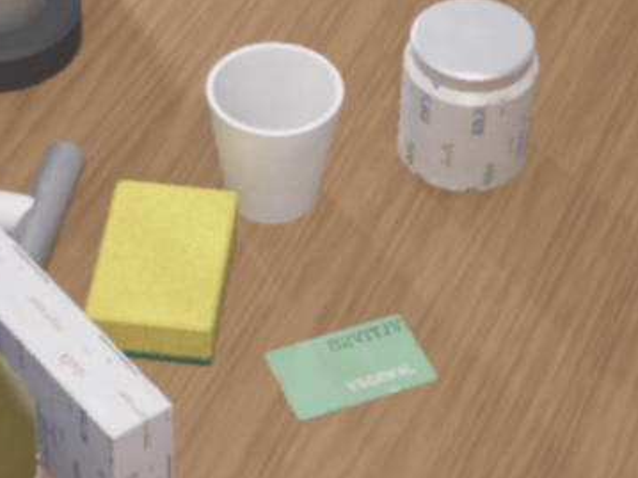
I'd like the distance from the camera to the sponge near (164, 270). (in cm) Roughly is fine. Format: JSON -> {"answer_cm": 144}
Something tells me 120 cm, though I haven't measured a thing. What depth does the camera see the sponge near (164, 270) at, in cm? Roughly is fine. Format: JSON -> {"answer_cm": 144}
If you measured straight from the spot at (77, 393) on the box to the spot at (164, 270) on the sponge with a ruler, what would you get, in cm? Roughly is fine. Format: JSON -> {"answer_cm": 16}
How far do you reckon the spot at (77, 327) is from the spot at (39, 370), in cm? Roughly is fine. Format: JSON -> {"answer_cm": 3}
